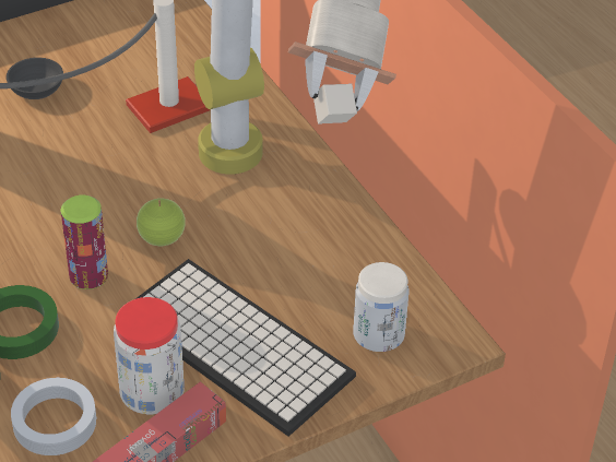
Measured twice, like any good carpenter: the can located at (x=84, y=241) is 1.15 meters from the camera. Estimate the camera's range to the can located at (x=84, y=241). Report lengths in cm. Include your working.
Depth ≈ 115.0 cm (as stated)
Answer: 115.0 cm
